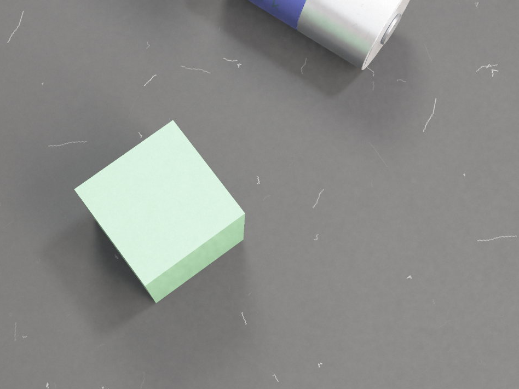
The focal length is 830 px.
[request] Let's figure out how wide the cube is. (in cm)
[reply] 3.7
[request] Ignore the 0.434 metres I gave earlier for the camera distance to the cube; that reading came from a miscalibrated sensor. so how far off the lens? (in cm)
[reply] 24.8
